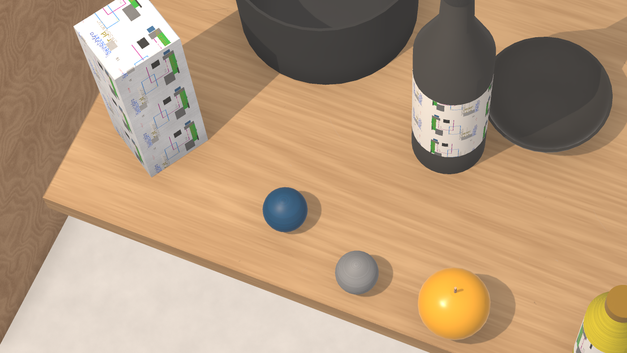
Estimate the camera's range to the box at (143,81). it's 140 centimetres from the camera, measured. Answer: 140 centimetres
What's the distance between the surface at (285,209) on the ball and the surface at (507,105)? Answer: 28 centimetres
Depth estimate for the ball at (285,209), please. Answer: 149 centimetres
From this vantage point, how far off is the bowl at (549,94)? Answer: 158 centimetres
